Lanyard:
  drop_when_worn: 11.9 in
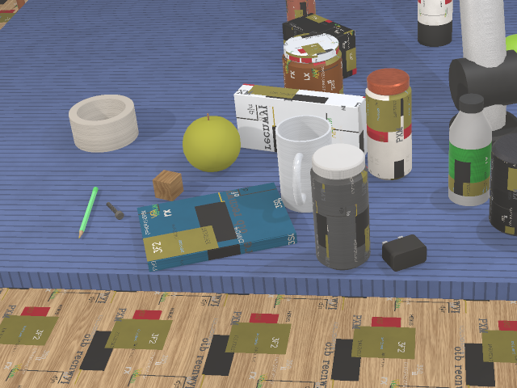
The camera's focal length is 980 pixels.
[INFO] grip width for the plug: 2 in
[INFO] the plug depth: 45.6 in
